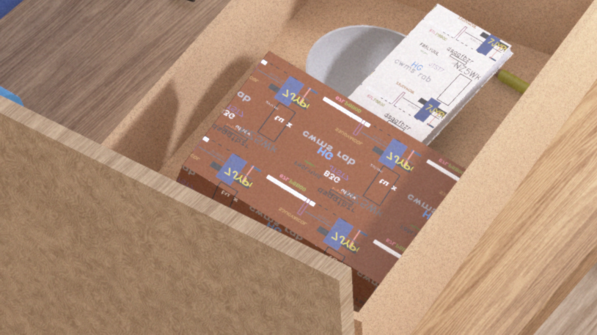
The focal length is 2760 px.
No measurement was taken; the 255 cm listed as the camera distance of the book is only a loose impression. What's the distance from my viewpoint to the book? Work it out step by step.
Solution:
True size ≈ 16.4 cm
Edges: (388, 121), (476, 26)
Apparent size = sqrt((476 - 388)^2 + (121 - 26)^2) = 129 px
Depth = focal length * true size / apparent size = 2760 * 16.4 / 129 = 350.9 cm
